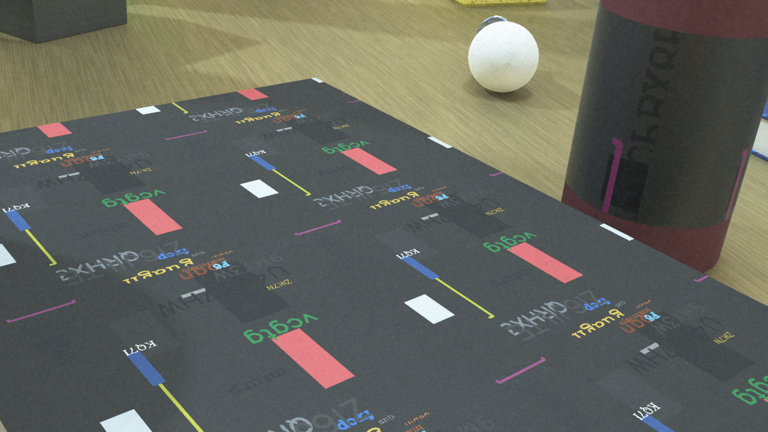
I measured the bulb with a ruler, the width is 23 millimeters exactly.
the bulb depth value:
280 millimeters.
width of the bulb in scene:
23 millimeters.
